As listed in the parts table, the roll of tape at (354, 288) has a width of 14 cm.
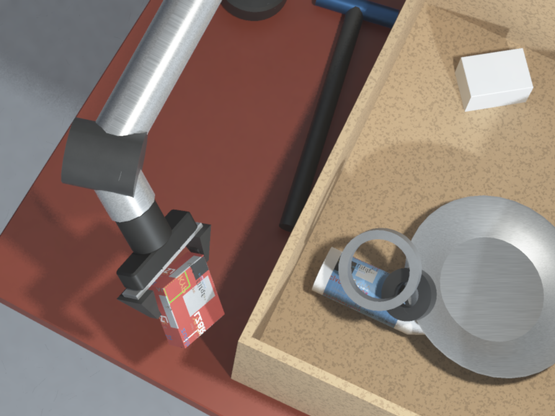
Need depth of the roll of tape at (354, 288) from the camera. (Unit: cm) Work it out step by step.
Physical span = 14.0 cm (as stated)
Edge pixels: (346, 294), (413, 244)
Span in the image = sqrt((413 - 346)^2 + (294 - 244)^2) = 84 px
Focal length: about 1750 px
Depth = focal length * physical span / span in the image = 1750 * 14.0 / 84 = 291.7 cm
